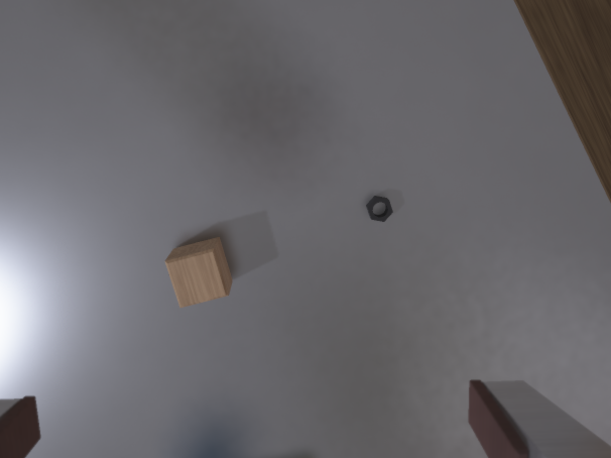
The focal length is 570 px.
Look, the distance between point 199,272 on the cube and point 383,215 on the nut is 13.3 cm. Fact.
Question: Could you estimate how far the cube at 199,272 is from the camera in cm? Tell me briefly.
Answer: It's 37.8 cm away.

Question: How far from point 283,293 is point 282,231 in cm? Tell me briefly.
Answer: It comes to 4.6 cm.

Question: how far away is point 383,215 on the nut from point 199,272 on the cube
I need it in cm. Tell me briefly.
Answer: That's given as 13.3 cm.

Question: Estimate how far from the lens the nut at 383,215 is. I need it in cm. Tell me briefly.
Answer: Depth: 40.3 cm.

